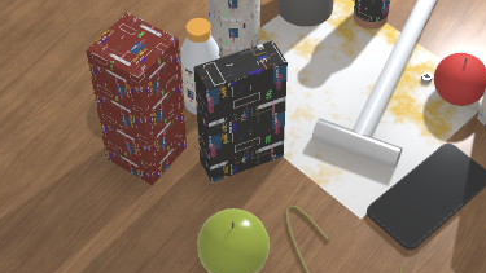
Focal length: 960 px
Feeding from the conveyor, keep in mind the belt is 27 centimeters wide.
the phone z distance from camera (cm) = 115.5
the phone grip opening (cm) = 7.4
